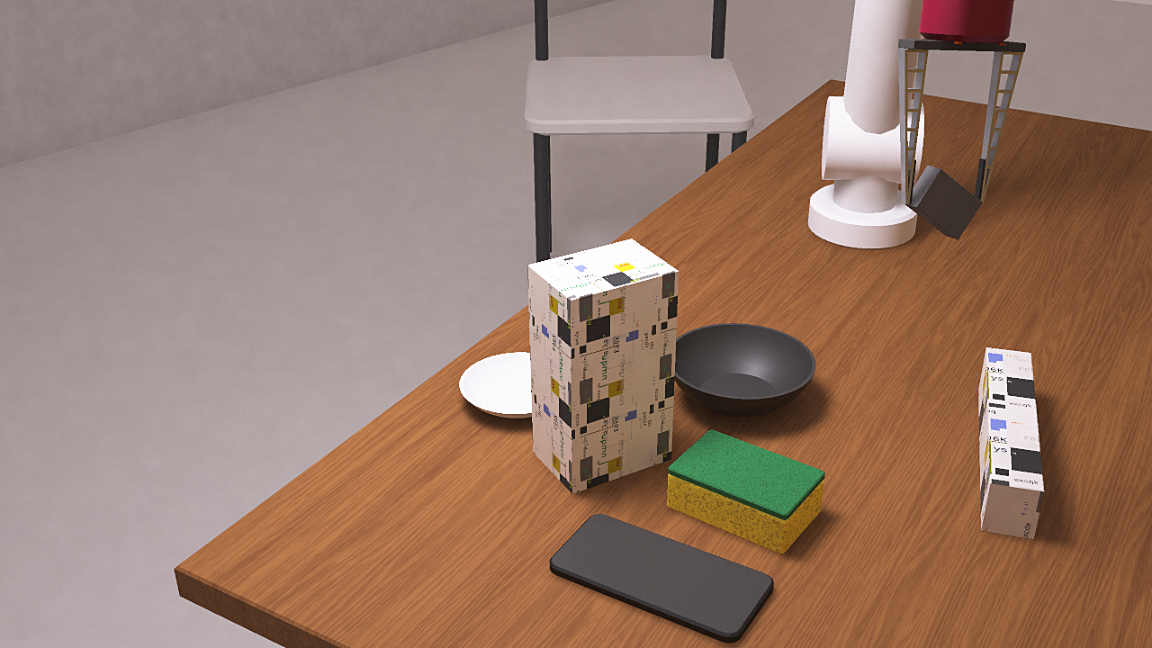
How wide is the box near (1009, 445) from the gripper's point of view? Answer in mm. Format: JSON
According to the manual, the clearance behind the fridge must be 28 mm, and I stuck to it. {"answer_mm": 43}
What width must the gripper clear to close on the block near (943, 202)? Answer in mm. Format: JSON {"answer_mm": 33}
